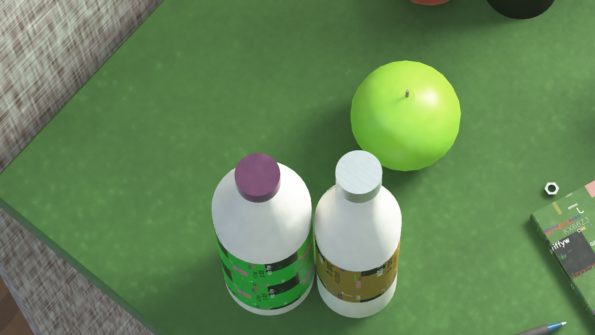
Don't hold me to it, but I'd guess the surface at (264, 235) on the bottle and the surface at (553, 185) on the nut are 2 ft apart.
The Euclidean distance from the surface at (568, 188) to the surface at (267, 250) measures 1 ft.
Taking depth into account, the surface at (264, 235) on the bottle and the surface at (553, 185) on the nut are 1 ft apart.
